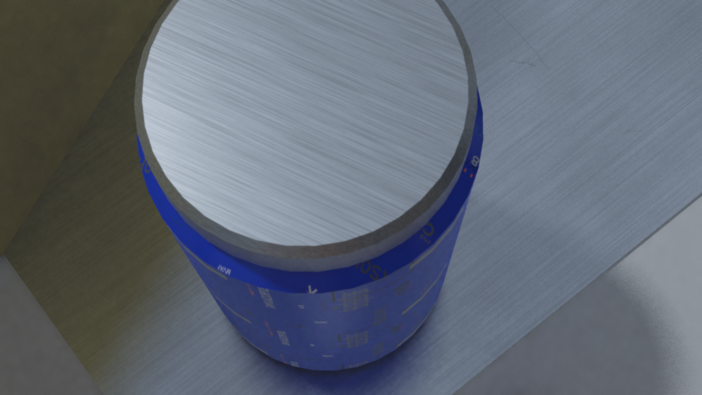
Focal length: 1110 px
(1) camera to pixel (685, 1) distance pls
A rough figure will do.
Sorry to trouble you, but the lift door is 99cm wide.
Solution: around 38cm
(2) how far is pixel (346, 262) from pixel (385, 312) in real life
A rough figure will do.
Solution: around 5cm
